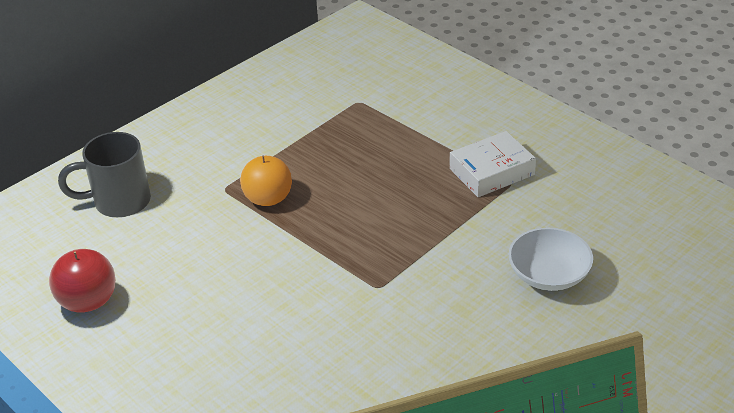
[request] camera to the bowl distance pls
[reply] 1.36m.
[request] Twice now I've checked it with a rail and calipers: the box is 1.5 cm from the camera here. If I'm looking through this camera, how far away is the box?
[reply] Roughly 1.46m. The 1.5 cm figure must have the wrong number or unit.
